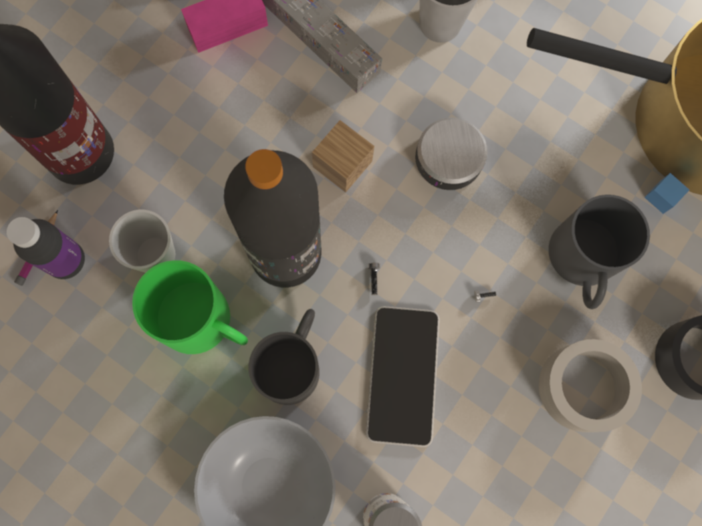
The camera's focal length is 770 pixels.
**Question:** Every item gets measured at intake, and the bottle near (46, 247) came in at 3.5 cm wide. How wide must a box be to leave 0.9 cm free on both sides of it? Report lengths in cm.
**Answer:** 5.3 cm

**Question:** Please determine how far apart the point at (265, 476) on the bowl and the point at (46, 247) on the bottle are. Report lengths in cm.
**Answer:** 25.9 cm

